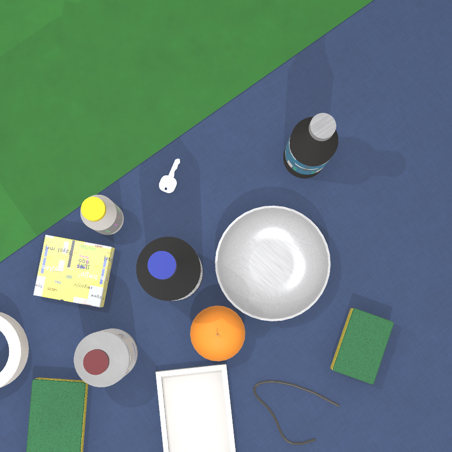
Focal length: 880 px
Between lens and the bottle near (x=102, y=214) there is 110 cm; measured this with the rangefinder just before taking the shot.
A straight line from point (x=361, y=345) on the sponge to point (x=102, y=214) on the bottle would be 39 cm long.
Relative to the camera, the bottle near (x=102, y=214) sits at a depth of 110 cm.
